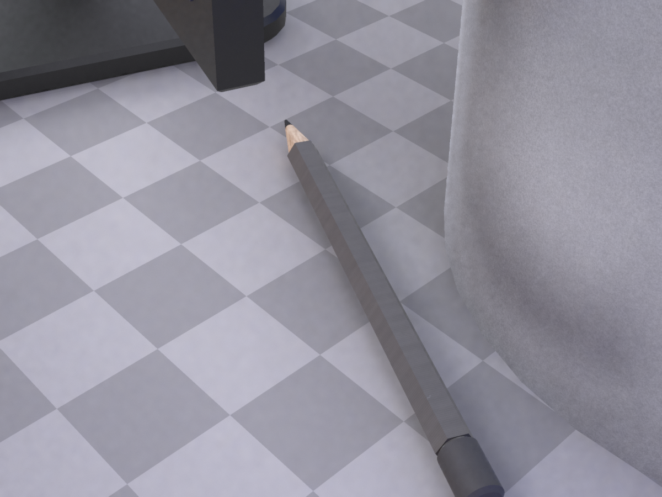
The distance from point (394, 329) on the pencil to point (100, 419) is 7 cm.
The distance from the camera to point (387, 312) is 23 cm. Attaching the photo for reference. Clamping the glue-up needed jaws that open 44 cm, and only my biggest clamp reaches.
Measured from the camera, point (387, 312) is 23 cm away.
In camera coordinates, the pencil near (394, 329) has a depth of 22.6 cm.
